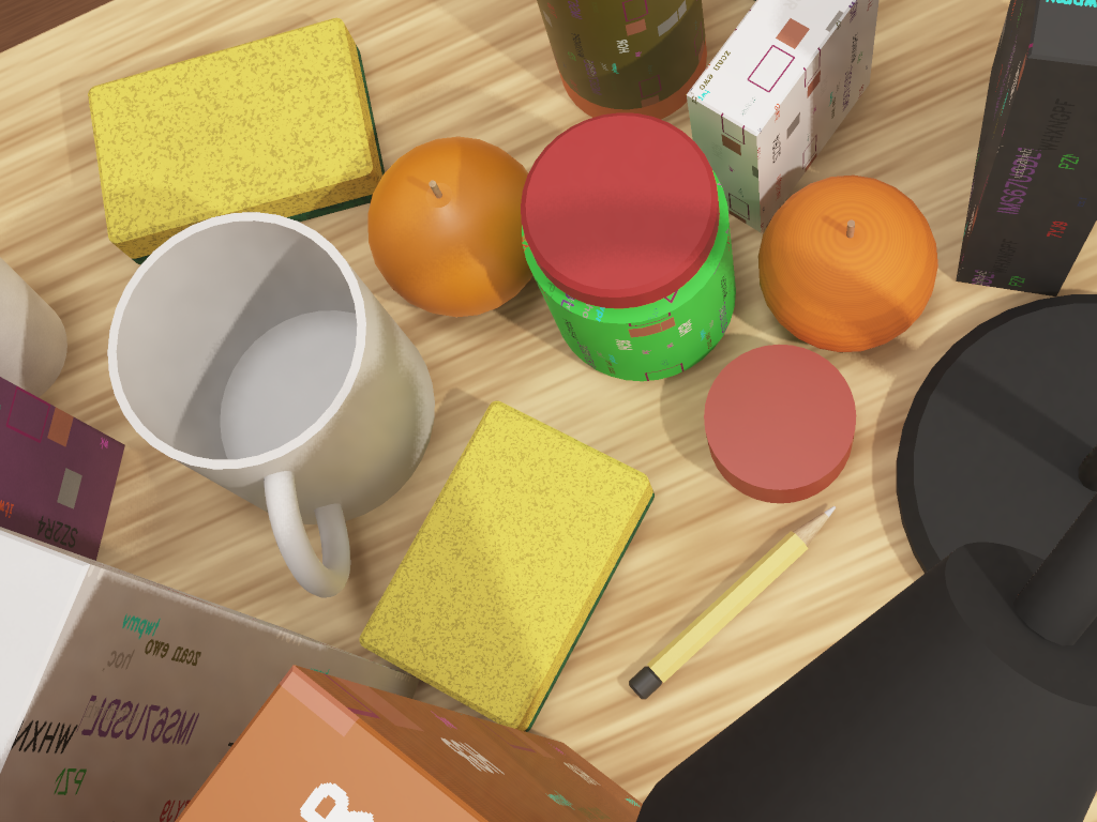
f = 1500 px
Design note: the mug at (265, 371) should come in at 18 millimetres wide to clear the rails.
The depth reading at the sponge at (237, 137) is 581 millimetres.
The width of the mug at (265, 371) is 79 millimetres.
